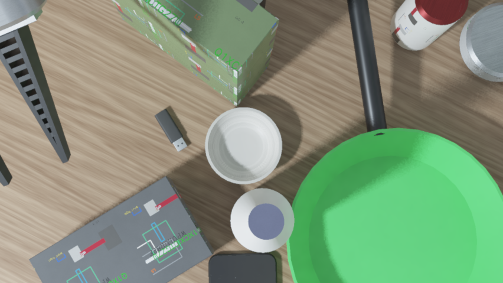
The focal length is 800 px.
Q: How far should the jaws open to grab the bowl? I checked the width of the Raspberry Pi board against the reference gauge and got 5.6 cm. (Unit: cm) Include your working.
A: Depth ≈ 88.0 cm
Opposite edges: (205, 145), (281, 145)
Apparent span = 281 − 205 = 76 px
Actual span = depth × apparent span / focal length = 88.0 × 76 / 800 = 8.4 cm
